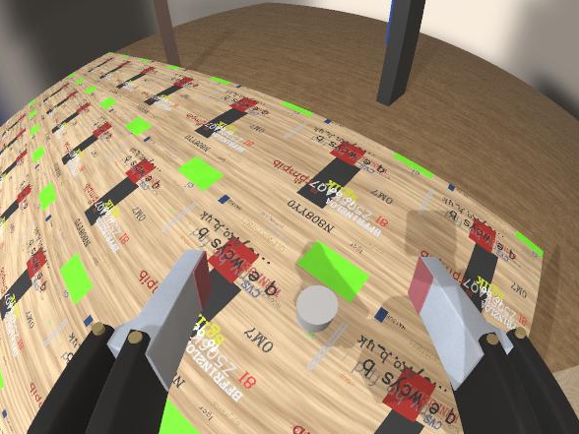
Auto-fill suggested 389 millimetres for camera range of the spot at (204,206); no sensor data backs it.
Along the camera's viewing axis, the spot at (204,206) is 266 millimetres out.
